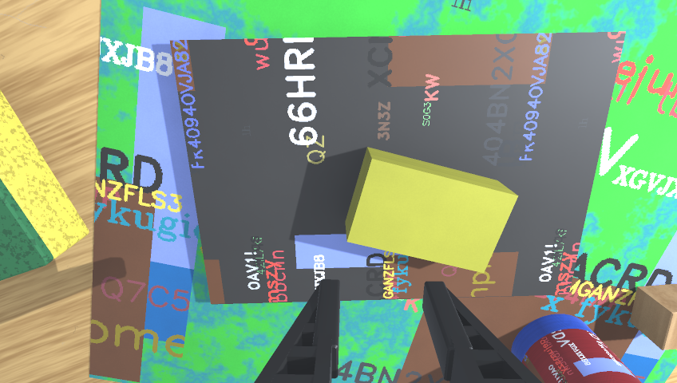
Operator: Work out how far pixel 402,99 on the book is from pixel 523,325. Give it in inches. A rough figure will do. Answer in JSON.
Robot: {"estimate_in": 7}
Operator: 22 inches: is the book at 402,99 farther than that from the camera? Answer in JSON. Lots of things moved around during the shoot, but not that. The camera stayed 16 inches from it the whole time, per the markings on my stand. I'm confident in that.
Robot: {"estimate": false}
